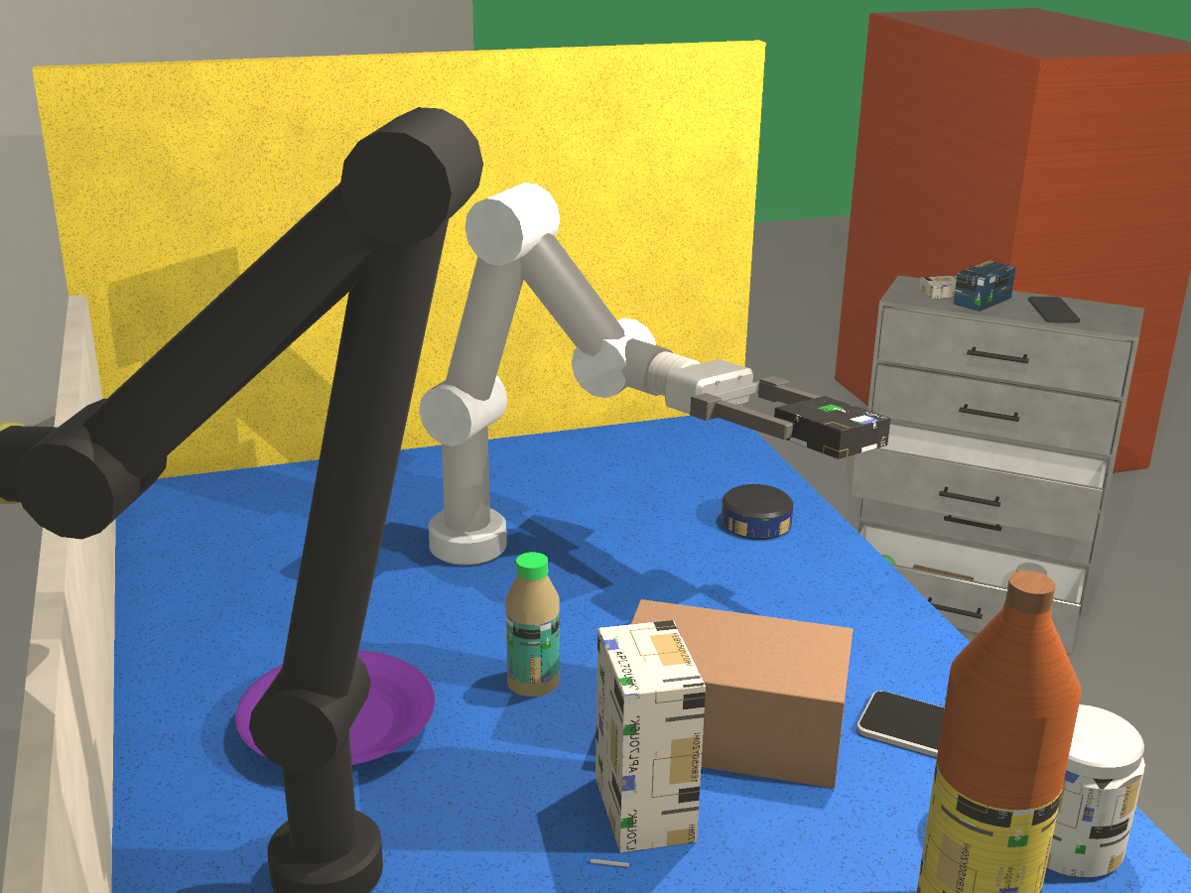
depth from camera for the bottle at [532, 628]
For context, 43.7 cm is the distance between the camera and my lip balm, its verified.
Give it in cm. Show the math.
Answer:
True size ≈ 14.4 cm
Opposite edges: (532, 553), (532, 696)
Size in pixels = 696 - 553 = 143 px
Focal length ≈ 1340 px
Depth = focal length * true size / size in pixels = 1340 * 14.4 / 143 = 134.9 cm
